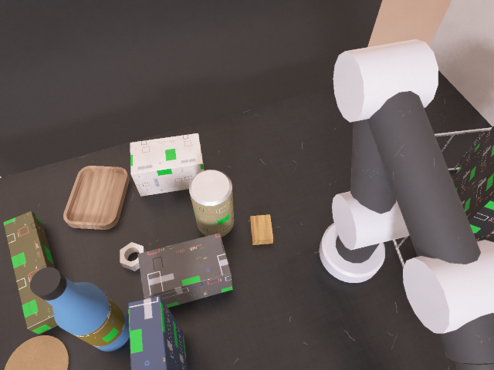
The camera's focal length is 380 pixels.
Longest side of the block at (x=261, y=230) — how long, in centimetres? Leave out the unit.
5
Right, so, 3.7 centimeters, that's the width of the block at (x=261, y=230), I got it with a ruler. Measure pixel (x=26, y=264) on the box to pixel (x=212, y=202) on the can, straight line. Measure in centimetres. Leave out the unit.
33.5
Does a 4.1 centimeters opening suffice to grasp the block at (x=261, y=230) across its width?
yes
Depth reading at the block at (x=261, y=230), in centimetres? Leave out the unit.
70.5
